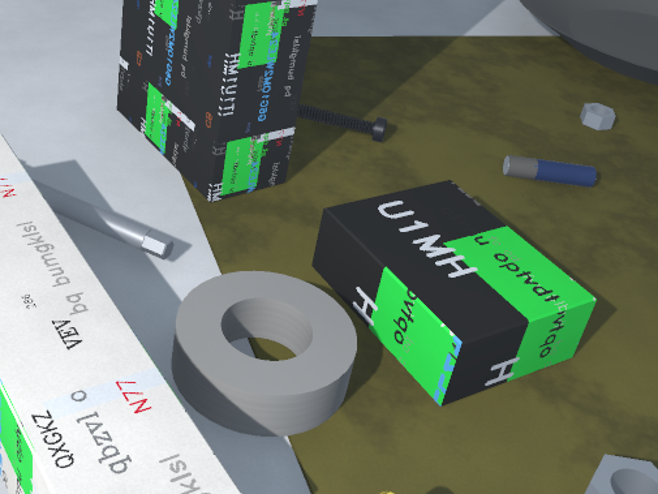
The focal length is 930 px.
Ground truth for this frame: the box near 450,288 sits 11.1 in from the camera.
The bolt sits 15.9 in from the camera.
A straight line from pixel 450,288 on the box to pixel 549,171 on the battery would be 5.2 in long.
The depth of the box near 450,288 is 11.1 in.
